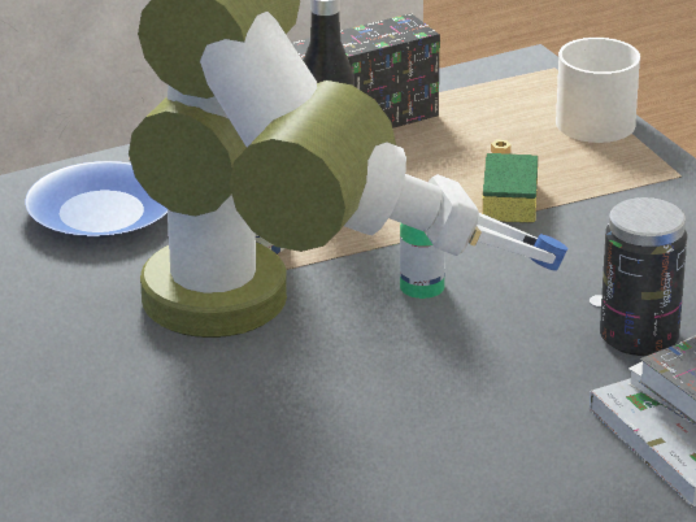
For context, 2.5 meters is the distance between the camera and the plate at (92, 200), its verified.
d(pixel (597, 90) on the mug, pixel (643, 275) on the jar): 0.4 meters
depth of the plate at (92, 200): 2.5 meters
